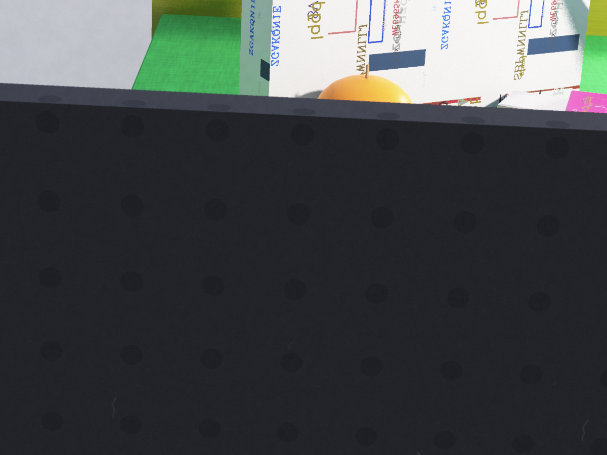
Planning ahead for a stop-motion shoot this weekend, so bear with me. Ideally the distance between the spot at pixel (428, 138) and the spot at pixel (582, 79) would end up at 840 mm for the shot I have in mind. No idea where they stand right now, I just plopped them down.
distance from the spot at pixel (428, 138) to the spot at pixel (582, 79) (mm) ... 951
